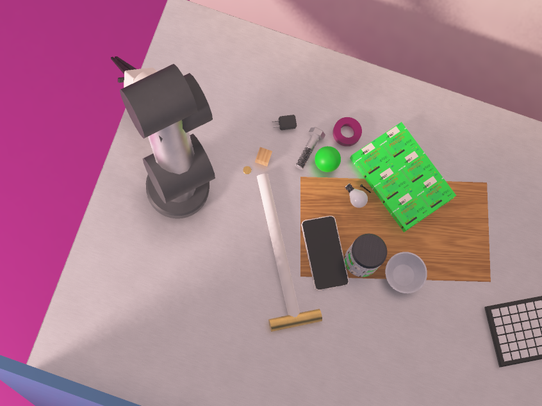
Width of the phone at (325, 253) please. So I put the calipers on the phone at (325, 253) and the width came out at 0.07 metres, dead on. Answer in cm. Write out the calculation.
Real span ≈ 7.0 cm, as given
Answer: 7.0 cm
